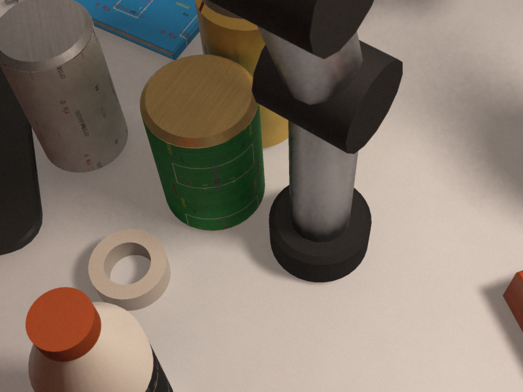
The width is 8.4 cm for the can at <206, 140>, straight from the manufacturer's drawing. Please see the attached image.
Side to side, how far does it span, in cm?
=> 8.4 cm
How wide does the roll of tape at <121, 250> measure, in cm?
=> 6.3 cm
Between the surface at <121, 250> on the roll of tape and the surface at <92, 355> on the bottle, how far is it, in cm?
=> 22 cm
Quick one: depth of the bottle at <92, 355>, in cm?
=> 39.3 cm
